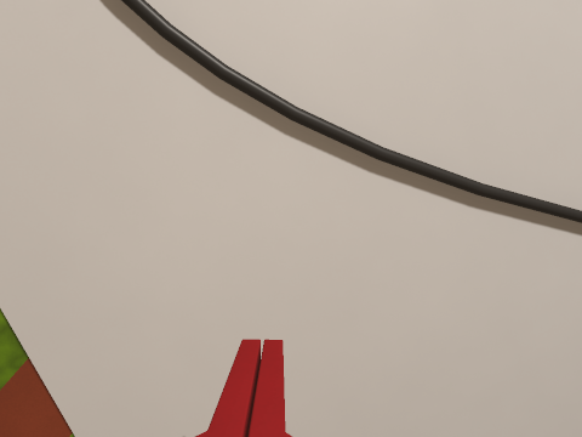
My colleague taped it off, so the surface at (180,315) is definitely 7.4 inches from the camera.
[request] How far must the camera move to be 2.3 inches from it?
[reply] 5.1 inches.
